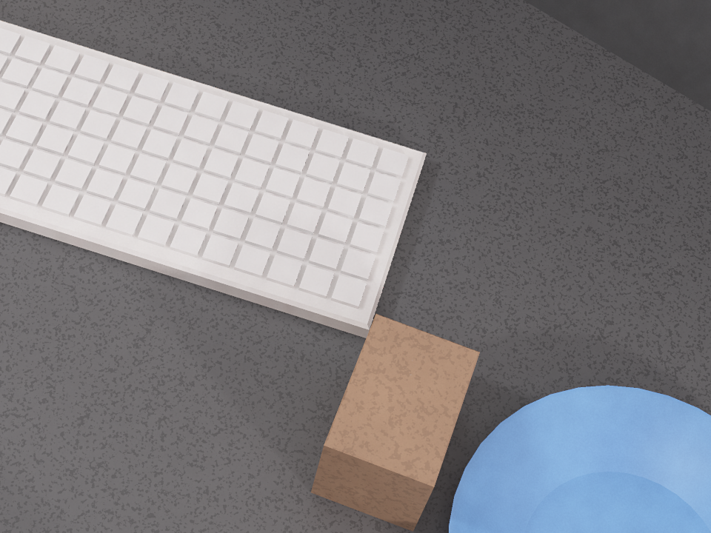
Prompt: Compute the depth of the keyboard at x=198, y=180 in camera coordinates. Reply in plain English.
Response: Around 31 inches.

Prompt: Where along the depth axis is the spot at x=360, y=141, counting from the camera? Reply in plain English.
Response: 32.2 inches from the camera.

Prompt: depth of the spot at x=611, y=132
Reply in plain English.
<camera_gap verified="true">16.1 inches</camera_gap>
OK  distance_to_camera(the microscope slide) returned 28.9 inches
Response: 16.1 inches from the camera.

